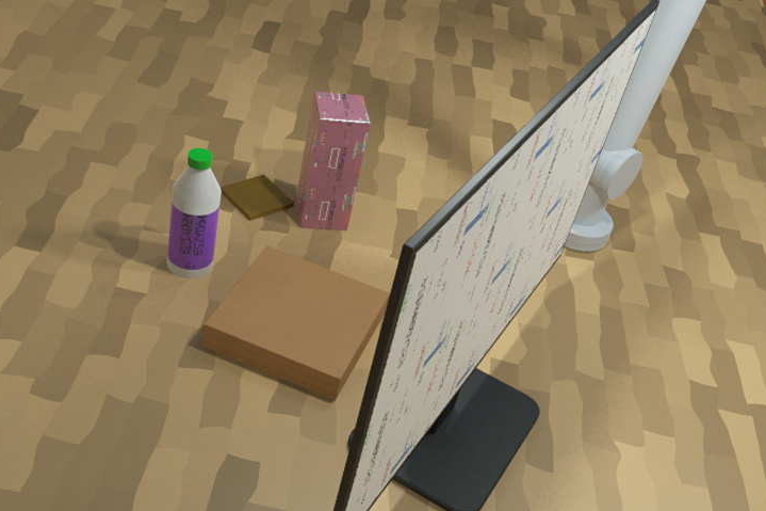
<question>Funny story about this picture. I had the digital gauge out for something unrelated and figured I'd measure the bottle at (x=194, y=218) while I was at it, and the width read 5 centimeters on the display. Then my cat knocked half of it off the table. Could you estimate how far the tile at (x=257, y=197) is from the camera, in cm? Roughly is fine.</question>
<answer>The distance from the camera to the tile at (x=257, y=197) is 125 centimeters.</answer>
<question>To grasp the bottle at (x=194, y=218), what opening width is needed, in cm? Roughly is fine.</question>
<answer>Edge to edge, the bottle at (x=194, y=218) spans 5 centimeters.</answer>
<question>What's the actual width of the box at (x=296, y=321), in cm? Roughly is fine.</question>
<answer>The box at (x=296, y=321) measures 16 centimeters across.</answer>
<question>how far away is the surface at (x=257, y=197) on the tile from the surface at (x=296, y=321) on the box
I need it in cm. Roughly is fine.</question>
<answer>Measured point to point, the surface at (x=296, y=321) on the box and the surface at (x=257, y=197) on the tile are 25 centimeters apart.</answer>
